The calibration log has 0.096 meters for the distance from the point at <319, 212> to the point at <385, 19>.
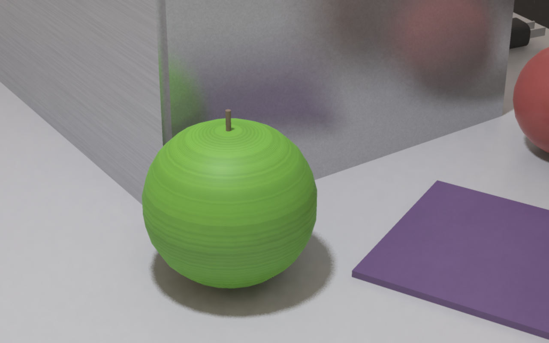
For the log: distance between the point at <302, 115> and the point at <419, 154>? 0.076 meters
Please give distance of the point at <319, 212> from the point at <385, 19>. 0.096 meters
